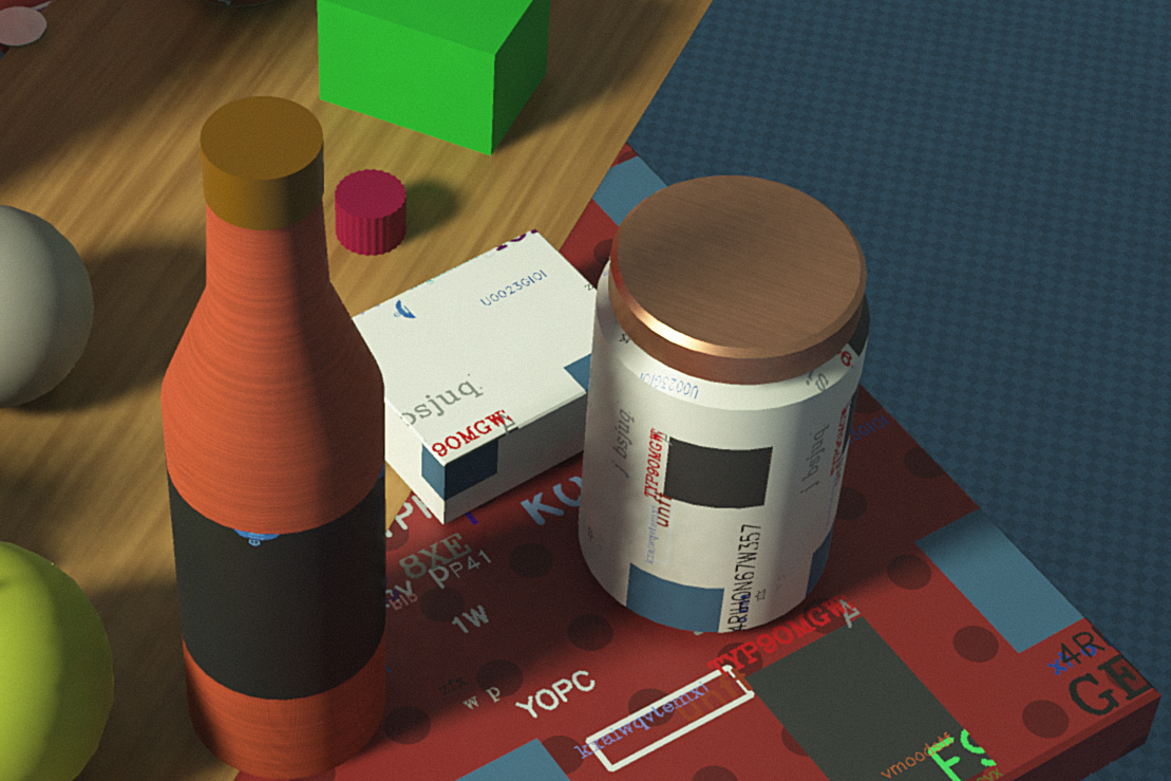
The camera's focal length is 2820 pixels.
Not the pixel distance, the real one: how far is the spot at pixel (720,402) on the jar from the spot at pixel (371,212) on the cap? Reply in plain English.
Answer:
The vector from the spot at pixel (720,402) on the jar to the spot at pixel (371,212) on the cap has a length of 21.7 cm.
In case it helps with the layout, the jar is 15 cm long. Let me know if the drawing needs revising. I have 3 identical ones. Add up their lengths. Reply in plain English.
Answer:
Going by the figure you gave, it's 45 cm.
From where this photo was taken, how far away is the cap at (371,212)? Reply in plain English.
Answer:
The cap at (371,212) is at a depth of 102 cm.
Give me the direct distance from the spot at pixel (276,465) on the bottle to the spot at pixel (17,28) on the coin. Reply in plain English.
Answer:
The distance from the spot at pixel (276,465) on the bottle to the spot at pixel (17,28) on the coin is 39.7 cm.
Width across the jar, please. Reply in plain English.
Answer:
For the jar, the width is 8.1 cm.
